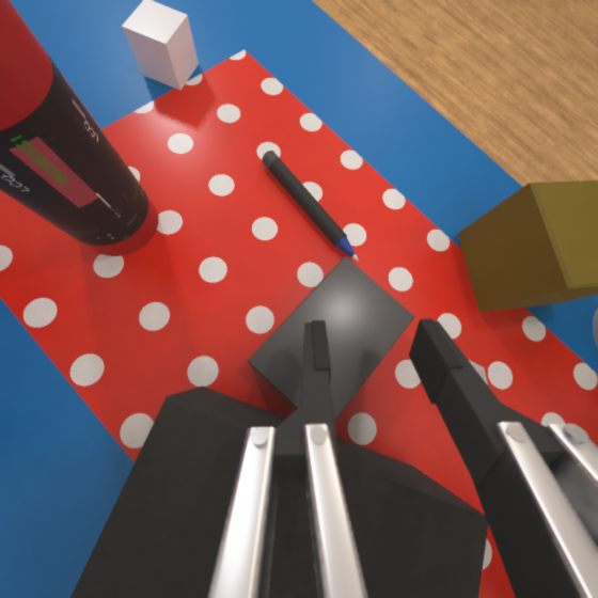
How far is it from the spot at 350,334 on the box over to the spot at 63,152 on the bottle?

roughly 145 mm

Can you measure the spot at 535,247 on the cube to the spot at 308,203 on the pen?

Around 128 mm, point to point.

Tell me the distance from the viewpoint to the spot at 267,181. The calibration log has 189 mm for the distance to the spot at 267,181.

You said it's 189 mm.

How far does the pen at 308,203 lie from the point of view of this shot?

It's 176 mm away.

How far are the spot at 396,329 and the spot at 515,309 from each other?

I get 102 mm.

